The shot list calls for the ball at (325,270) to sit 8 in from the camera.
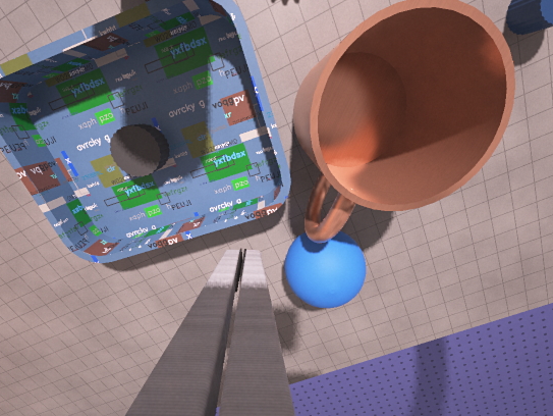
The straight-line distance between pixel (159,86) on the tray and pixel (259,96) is 3 in.
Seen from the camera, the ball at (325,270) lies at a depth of 7 in.
